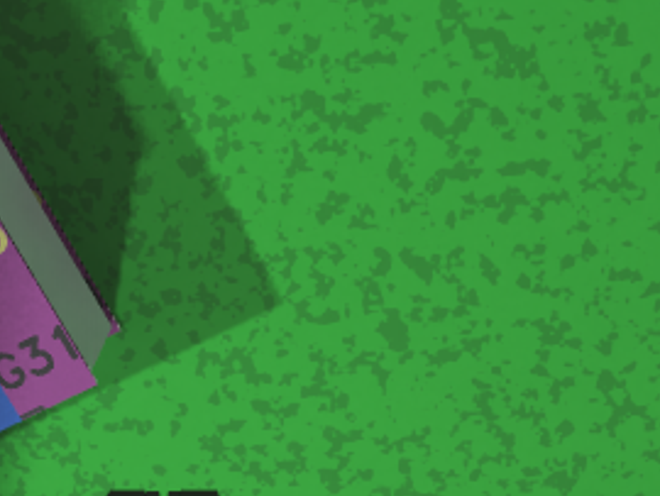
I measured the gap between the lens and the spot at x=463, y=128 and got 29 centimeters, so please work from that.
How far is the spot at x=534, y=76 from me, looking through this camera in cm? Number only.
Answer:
28.6
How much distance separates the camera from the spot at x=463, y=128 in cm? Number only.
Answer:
29
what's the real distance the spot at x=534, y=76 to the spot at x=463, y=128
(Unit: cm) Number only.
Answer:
2.5
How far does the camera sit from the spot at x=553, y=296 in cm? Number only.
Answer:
30.8
